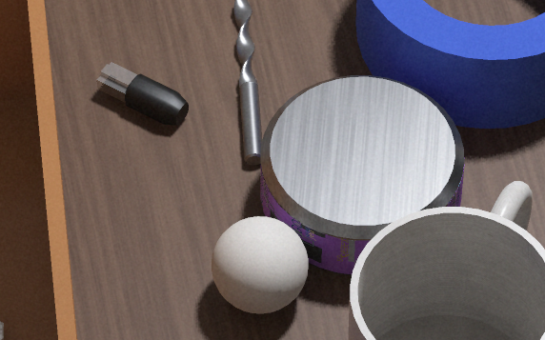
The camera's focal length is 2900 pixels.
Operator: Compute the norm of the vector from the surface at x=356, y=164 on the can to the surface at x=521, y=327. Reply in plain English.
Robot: Taking depth into account, the surface at x=356, y=164 on the can and the surface at x=521, y=327 are 0.097 metres apart.
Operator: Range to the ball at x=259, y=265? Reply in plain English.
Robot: The camera depth at the ball at x=259, y=265 is 1.166 metres.
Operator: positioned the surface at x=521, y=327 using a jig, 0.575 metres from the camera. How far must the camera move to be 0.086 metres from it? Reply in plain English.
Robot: It works out to 0.489 metres.
